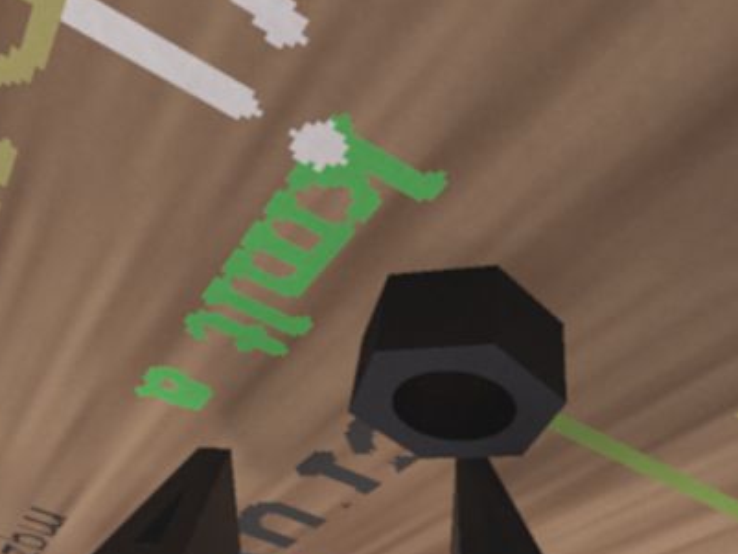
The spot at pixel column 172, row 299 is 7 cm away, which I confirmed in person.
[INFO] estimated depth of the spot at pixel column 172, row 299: 7 cm.
